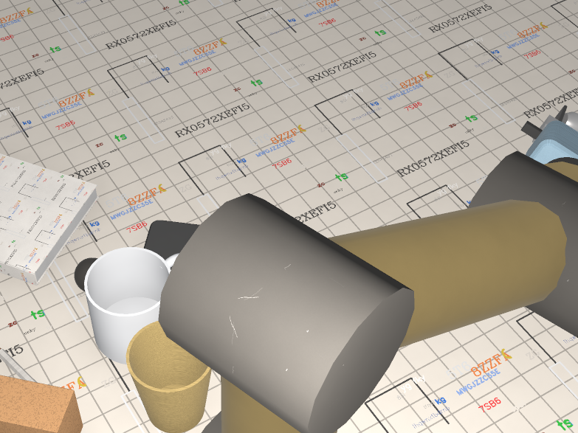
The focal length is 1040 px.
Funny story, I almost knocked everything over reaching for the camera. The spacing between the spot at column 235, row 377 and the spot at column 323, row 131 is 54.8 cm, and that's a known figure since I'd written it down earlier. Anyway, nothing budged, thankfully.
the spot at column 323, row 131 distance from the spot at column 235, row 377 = 54.8 cm.
